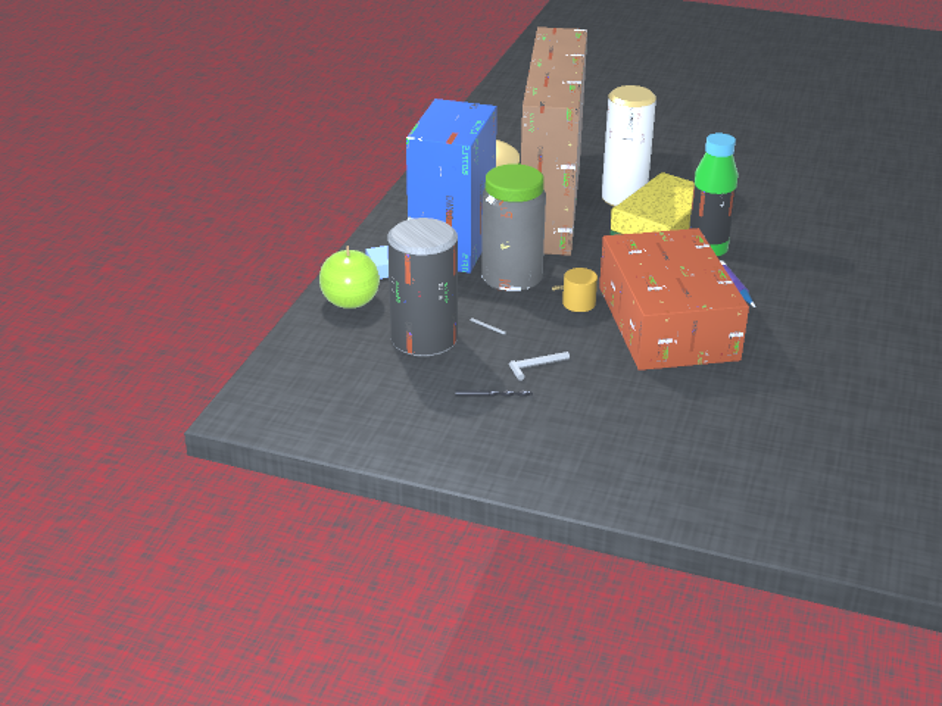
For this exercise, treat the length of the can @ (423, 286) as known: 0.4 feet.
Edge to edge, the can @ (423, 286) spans 0.2 feet.
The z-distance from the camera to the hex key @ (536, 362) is 3.8 feet.
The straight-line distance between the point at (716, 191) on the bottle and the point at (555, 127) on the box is 0.6 feet.
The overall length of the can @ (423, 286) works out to 0.4 feet.
